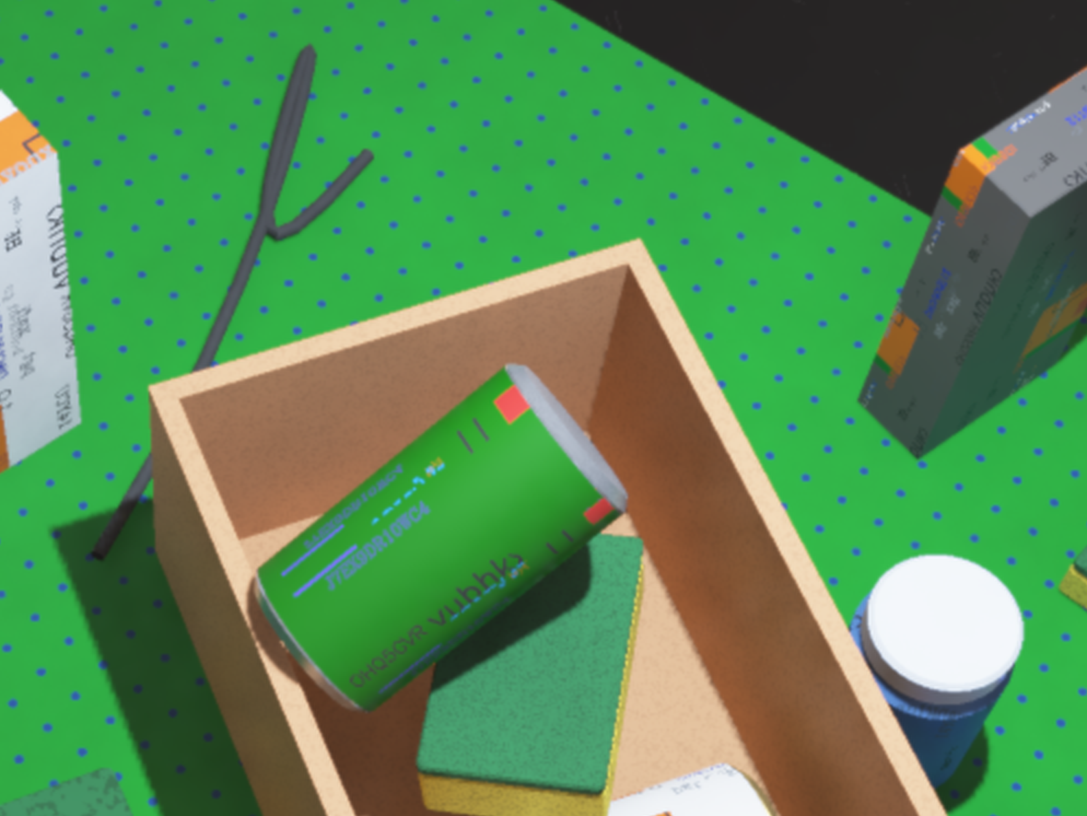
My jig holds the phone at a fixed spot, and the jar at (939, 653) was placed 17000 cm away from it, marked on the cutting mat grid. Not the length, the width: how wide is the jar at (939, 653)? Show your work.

17000 cm can't be right, so I'll go by the picture.
Depth ≈ 92.2 cm
Opposite edges: (882, 694), (1021, 620)
Span in the image = √((1021 - 882)² + (694 - 620)²) = 157 px
Focal length ≈ 2510 px
Actual span = depth · span in the image / focal length = 92.2 · 157 / 2510 = 5.8 cm
